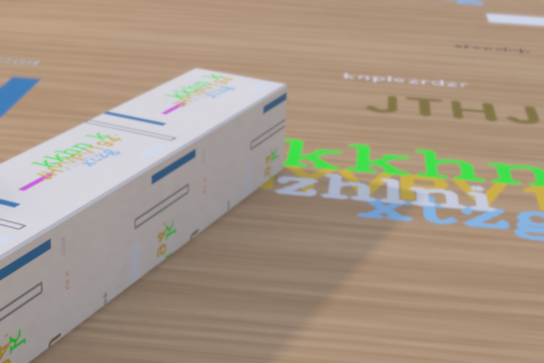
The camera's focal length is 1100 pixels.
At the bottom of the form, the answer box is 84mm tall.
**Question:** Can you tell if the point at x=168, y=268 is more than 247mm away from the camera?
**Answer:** Yes.

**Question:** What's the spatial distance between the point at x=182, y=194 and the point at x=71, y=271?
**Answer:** Around 66mm.

